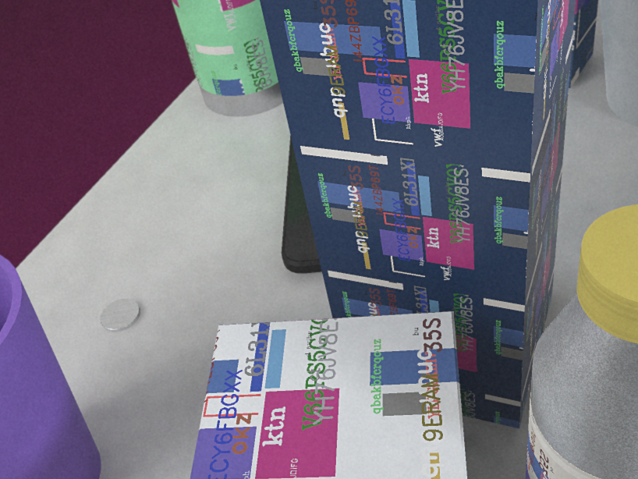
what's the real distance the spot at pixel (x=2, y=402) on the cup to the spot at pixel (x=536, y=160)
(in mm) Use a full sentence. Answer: From the spot at pixel (x=2, y=402) on the cup to the spot at pixel (x=536, y=160) it is 176mm.
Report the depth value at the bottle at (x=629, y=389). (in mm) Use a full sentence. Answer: The bottle at (x=629, y=389) has a depth from the camera of 172mm.
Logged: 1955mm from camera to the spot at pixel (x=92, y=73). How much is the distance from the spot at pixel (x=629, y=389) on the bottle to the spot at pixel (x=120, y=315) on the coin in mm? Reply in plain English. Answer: Straight-line distance, the spot at pixel (x=629, y=389) on the bottle to the spot at pixel (x=120, y=315) on the coin: 237mm.
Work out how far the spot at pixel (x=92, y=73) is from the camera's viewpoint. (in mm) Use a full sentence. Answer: The distance between the lens and the spot at pixel (x=92, y=73) is 1955mm.
